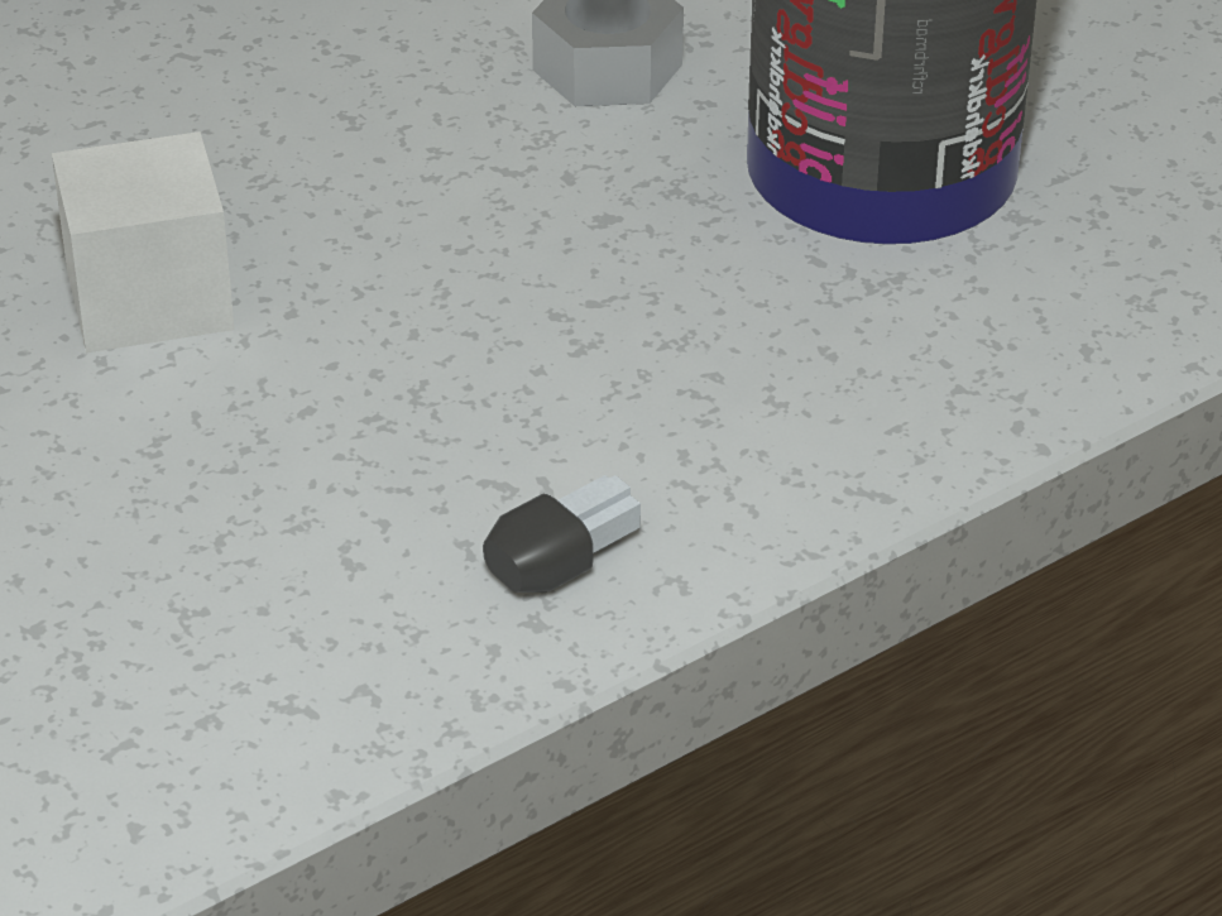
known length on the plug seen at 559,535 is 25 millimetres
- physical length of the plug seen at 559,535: 25 millimetres
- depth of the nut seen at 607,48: 597 millimetres
